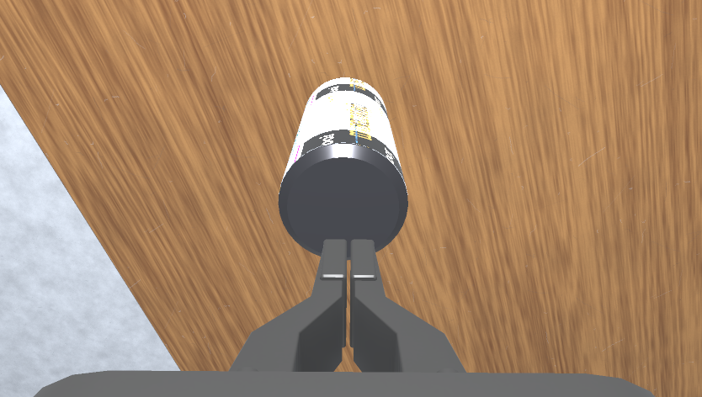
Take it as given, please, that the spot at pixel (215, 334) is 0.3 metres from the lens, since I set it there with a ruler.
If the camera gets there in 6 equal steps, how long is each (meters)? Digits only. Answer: 0.05
